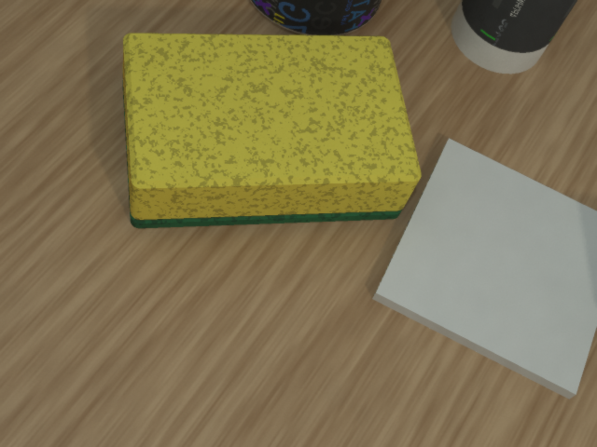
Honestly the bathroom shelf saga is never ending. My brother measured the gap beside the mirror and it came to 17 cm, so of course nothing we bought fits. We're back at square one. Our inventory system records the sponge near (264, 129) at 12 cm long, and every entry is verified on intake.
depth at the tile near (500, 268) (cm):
38.5
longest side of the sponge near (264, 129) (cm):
12
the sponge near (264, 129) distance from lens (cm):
36.1
